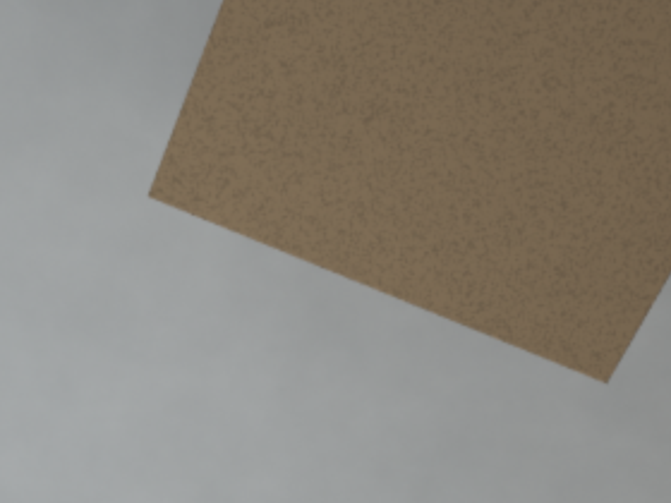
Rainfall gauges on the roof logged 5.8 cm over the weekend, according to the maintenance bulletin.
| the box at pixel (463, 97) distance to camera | 35.2 cm |
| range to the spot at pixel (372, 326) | 48.4 cm |
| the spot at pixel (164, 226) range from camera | 47.3 cm |
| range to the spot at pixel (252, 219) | 37 cm |
